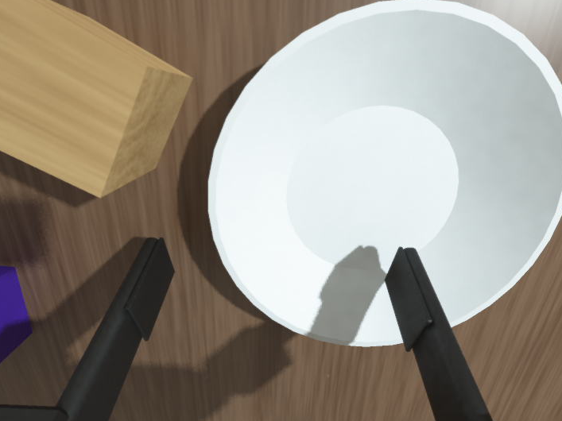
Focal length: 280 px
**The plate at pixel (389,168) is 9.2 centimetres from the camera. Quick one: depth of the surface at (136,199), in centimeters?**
9.9 centimetres.

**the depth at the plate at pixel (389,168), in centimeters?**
9.2 centimetres.

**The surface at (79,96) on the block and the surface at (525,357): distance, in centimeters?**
18.6 centimetres.

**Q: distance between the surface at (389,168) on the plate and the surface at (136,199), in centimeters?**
8.6 centimetres.

